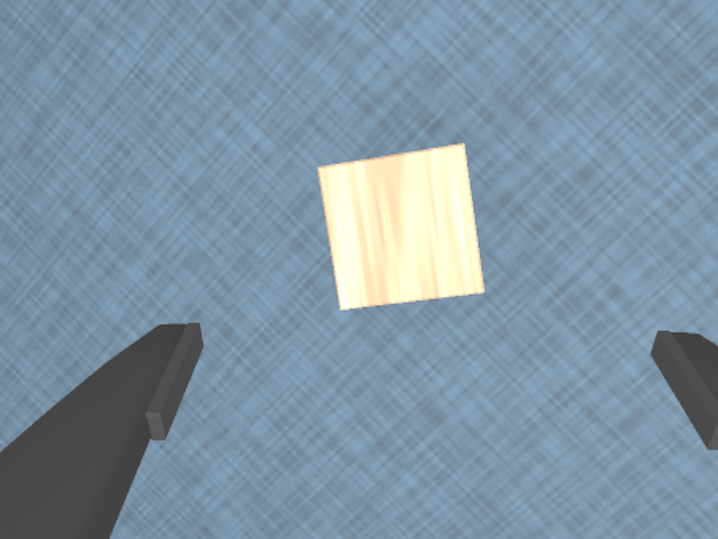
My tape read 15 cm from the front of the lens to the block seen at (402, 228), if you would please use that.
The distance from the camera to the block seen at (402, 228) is 15 cm.
